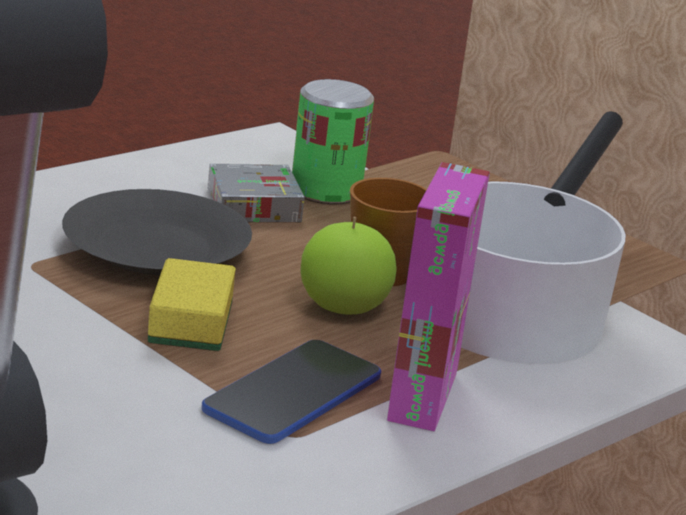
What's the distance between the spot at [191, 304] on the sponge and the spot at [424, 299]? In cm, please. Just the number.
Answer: 21.6
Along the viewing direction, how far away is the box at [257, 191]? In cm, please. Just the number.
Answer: 150.9
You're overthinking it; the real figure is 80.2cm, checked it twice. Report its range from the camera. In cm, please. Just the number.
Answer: 80.2
